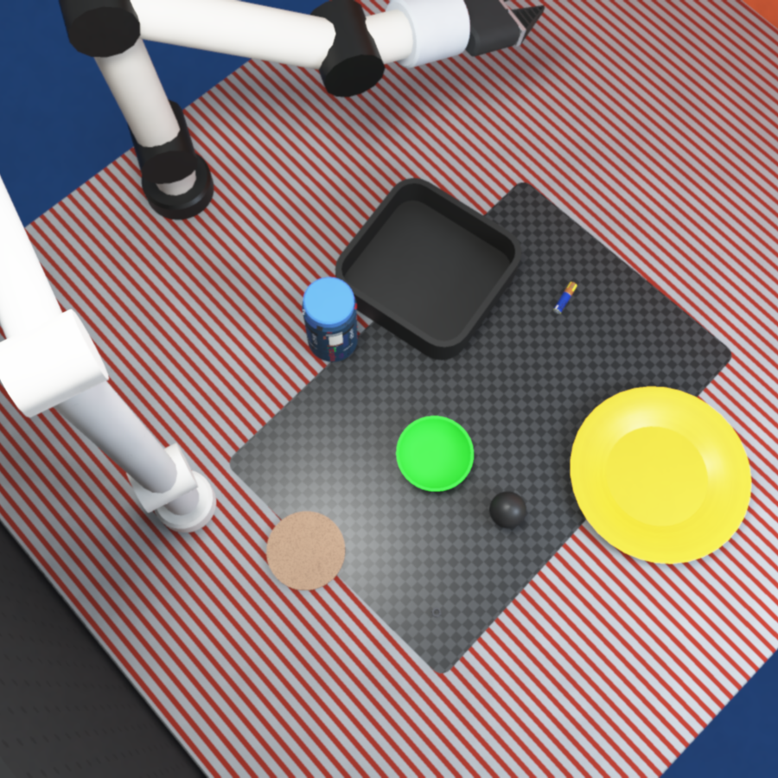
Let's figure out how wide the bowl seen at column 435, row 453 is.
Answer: 89 mm
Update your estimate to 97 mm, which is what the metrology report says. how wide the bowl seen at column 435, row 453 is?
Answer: 97 mm
